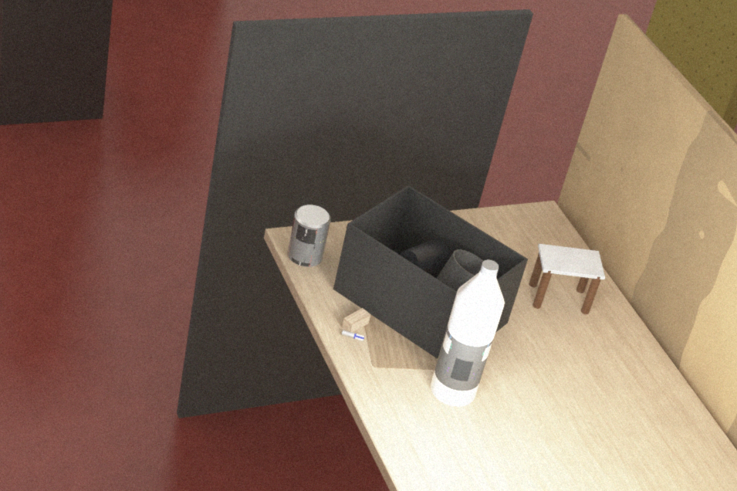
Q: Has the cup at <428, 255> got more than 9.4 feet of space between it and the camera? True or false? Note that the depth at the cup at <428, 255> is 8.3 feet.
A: False.
